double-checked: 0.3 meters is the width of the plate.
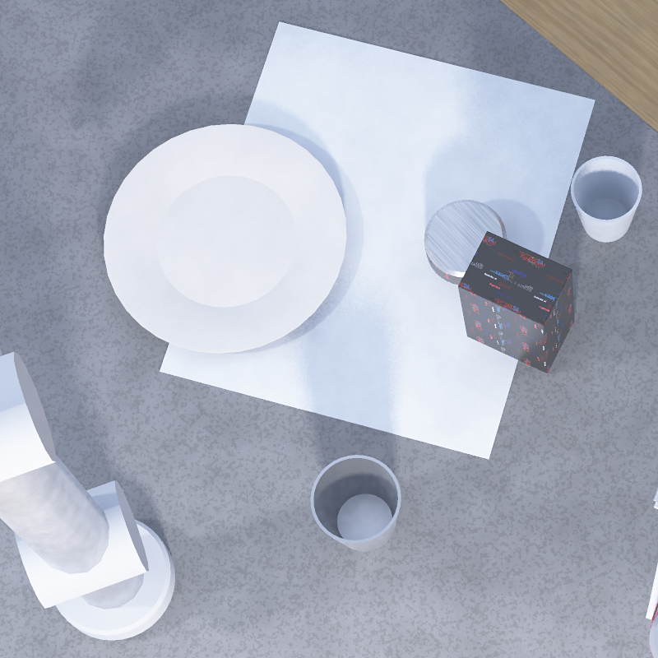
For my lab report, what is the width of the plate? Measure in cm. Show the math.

Actual size = 30.0 cm (given)
No estimate is needed, so the answer is 30.0 cm.
